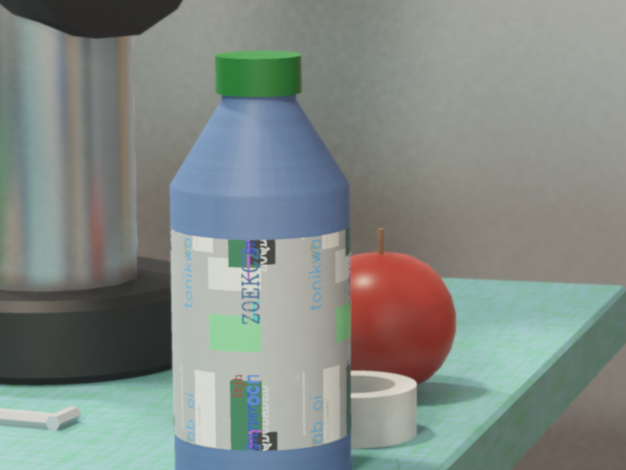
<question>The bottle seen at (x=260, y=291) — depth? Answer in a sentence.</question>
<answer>I'd say 922 mm.</answer>
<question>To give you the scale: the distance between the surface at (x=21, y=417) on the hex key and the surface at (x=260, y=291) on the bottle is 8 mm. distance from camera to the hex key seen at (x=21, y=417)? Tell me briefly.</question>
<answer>1034 mm, roughly.</answer>
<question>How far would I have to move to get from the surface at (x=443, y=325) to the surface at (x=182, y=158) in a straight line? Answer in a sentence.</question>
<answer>That's roughly 535 mm.</answer>
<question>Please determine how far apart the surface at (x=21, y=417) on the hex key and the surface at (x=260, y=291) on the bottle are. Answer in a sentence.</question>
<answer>About 155 mm, going by the photo. Is 8 mm a typo?</answer>
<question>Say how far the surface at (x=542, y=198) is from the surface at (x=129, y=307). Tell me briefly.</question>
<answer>Roughly 466 mm.</answer>
